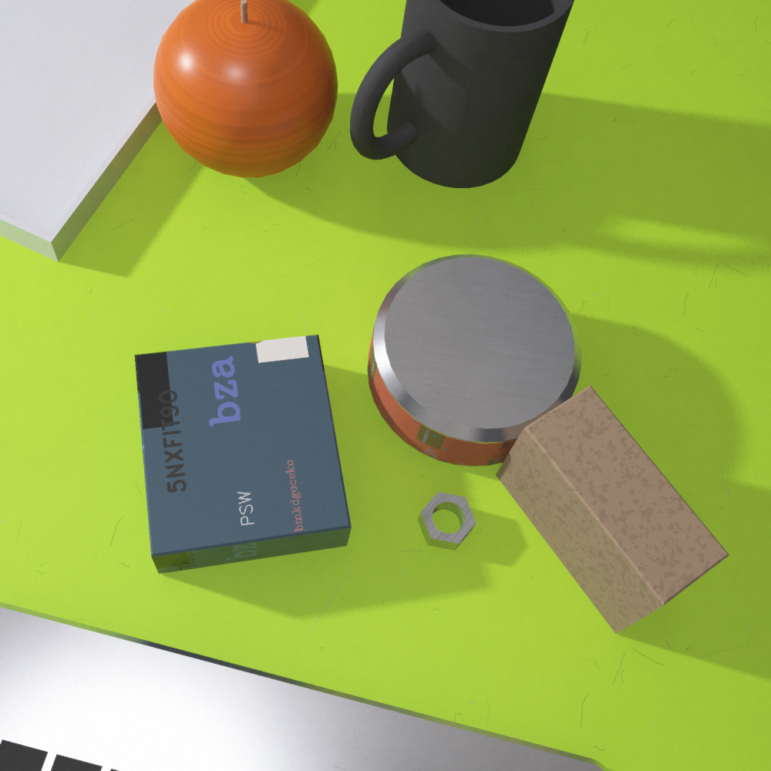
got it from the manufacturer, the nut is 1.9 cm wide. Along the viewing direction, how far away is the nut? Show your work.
Actual size = 1.9 cm (as stated)
Edges: (427, 505), (465, 537)
Apparent size = sqrt((465 - 427)^2 + (537 - 505)^2) = 50 px
Focal length: about 970 px
Depth = focal length * actual size / apparent size = 970 * 1.9 / 50 = 36.9 cm
